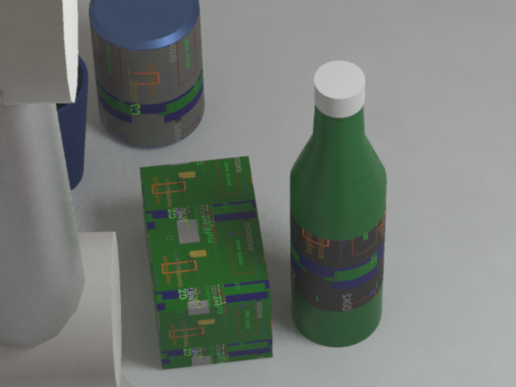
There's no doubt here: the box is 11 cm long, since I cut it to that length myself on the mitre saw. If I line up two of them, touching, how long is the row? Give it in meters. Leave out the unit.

0.22

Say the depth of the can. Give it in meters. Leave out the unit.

1.37

